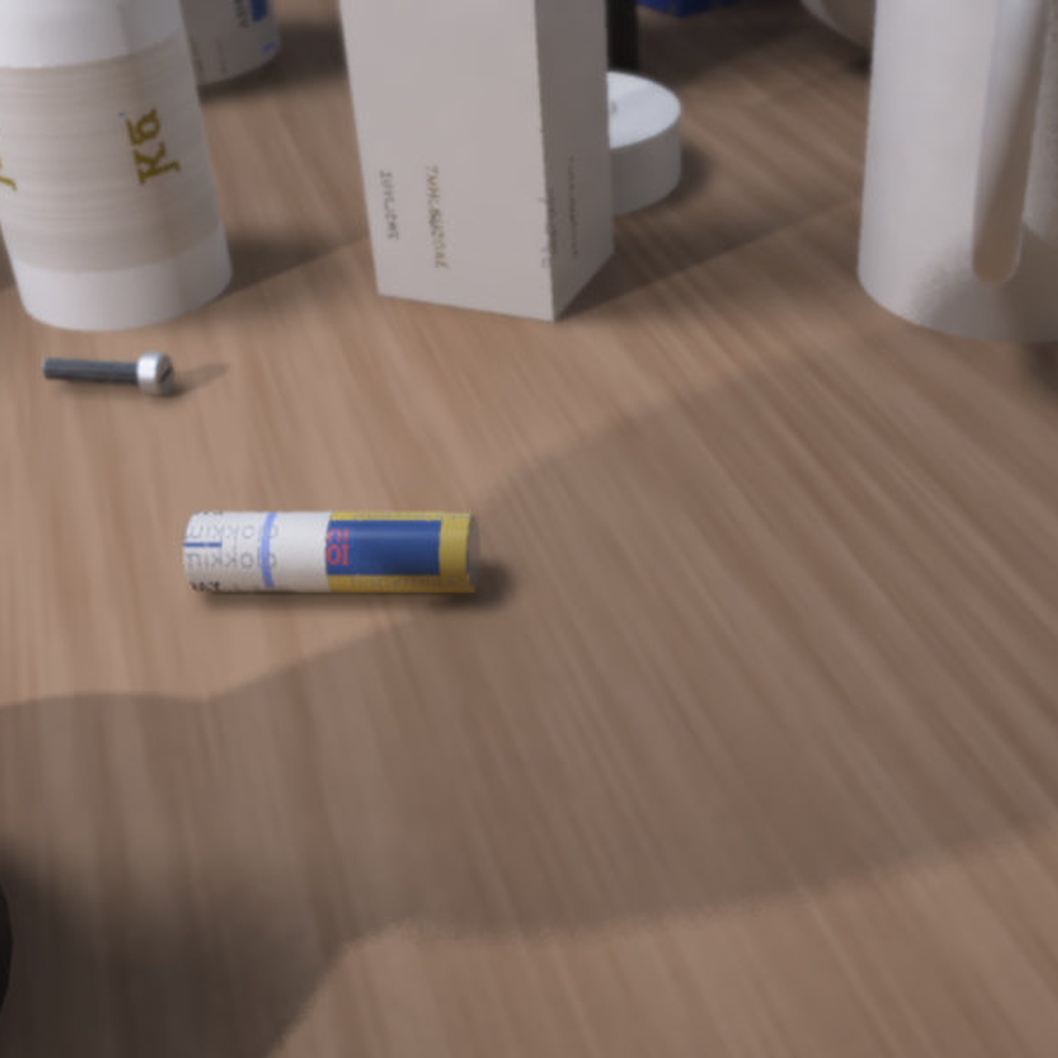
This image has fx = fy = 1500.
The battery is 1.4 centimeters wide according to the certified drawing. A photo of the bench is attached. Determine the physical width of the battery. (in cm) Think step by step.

Actual span ~ 1.4 cm (from the question)
Answer: 1.4 cm
